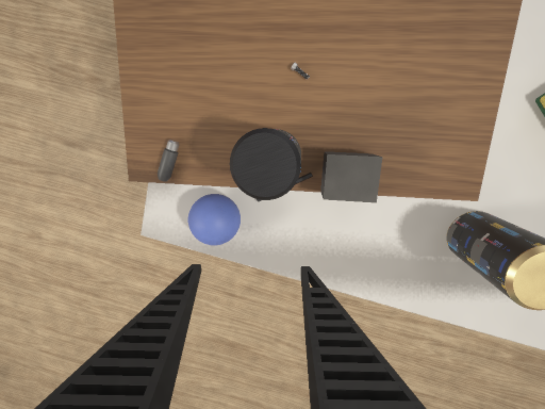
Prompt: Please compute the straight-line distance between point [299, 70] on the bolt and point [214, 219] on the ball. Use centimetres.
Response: 20.4 cm

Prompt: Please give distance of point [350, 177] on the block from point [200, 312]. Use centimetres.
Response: 112.2 cm

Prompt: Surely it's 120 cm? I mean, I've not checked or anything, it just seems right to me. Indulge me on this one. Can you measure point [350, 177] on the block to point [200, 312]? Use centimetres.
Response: 112.2 cm

